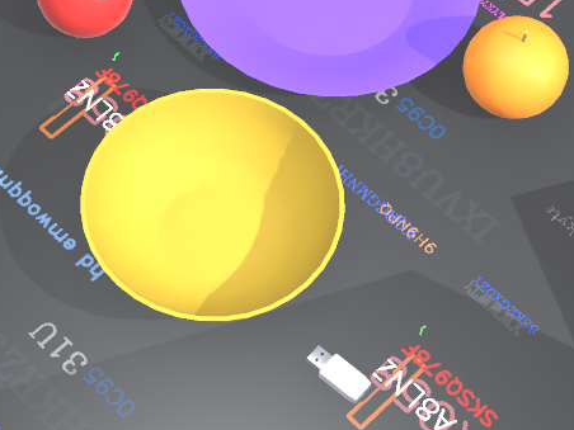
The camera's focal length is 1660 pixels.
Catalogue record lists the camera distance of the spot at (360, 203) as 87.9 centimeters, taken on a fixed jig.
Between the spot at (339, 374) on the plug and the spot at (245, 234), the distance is 9.2 centimeters.
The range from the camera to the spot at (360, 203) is 87.9 centimeters.
